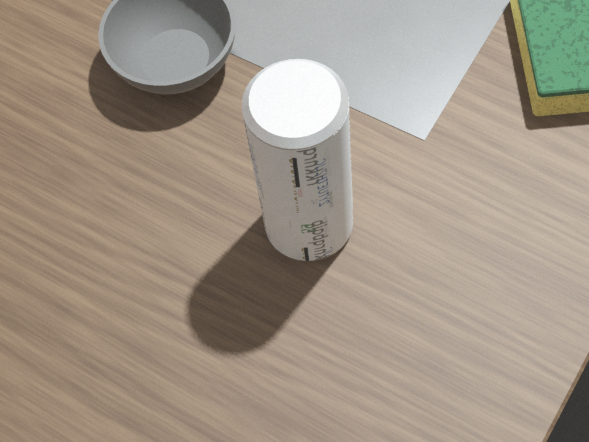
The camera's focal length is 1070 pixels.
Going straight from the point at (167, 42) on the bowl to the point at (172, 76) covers 28 mm.
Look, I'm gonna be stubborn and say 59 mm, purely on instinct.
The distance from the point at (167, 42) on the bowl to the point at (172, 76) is 28 mm.
